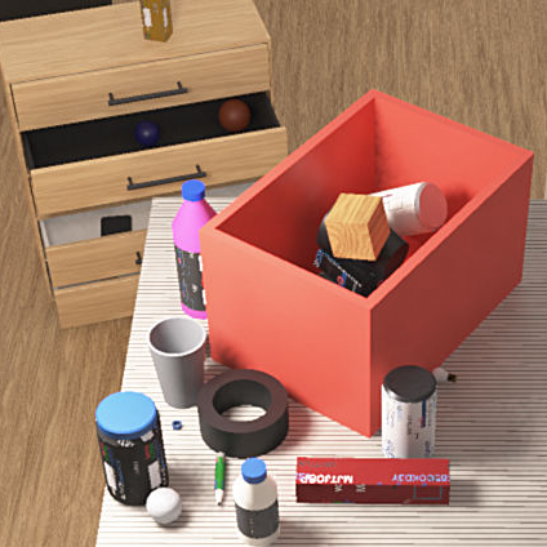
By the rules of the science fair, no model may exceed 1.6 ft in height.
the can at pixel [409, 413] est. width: 0.2 ft
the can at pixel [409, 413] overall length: 0.4 ft
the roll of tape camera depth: 6.2 ft
